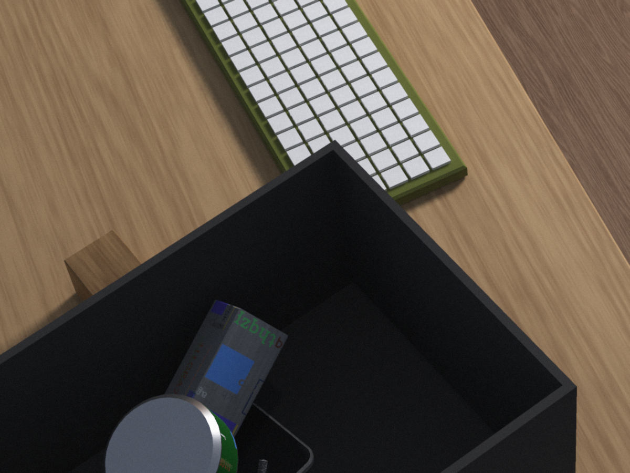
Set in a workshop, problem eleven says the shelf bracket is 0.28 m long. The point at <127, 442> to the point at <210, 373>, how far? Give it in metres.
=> 0.09
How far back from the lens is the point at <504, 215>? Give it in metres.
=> 1.5
